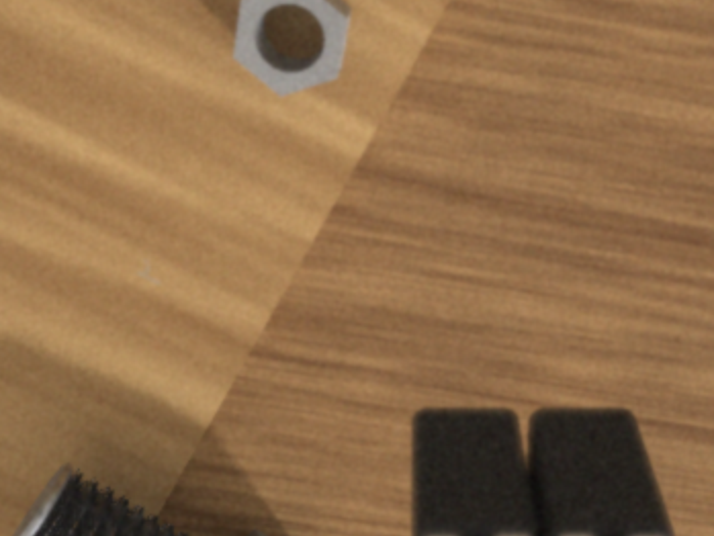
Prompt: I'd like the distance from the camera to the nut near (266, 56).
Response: 132 millimeters

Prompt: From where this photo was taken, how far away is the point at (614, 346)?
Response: 152 millimeters

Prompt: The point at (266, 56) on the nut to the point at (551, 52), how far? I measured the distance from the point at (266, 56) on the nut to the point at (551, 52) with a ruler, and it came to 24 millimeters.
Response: 24 millimeters

